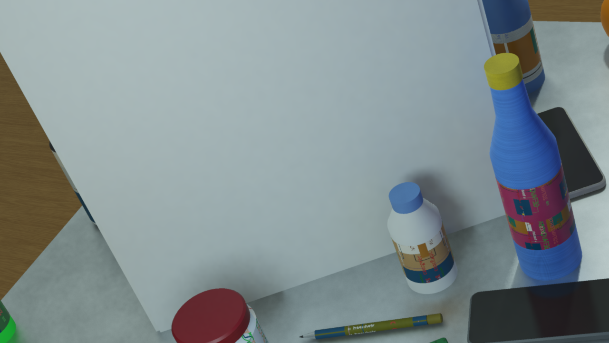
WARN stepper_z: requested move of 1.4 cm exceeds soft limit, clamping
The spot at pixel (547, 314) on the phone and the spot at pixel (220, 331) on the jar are 30 cm apart.
